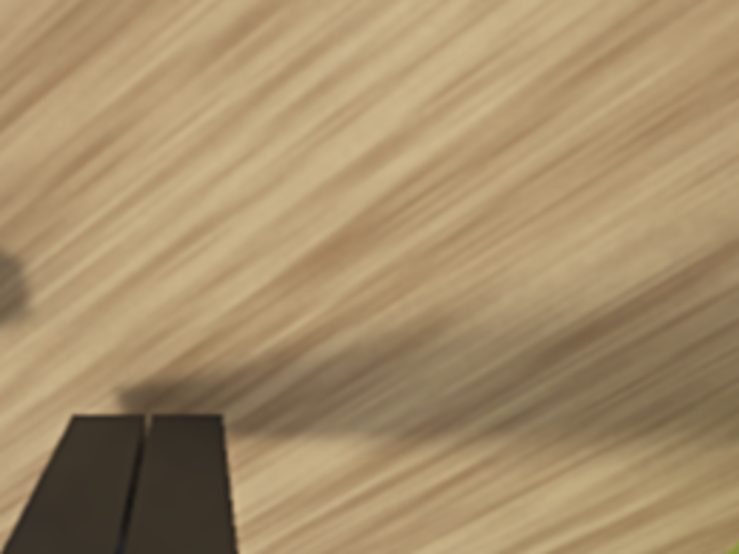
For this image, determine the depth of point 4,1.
83 mm.
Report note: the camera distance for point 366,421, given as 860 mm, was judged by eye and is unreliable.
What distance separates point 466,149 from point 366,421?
27 mm.
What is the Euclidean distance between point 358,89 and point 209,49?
10 mm.
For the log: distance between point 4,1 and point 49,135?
11 mm.
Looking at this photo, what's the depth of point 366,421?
108 mm.
